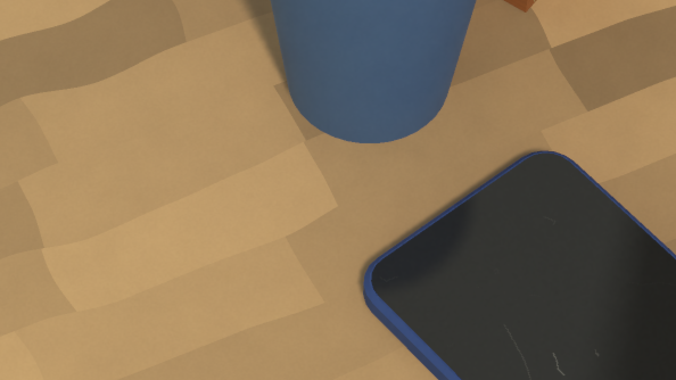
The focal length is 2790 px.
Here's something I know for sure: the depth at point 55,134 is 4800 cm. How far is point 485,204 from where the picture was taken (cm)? 77.4 cm
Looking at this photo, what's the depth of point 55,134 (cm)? Roughly 79.5 cm. The 4800 cm figure must have the wrong number or unit.
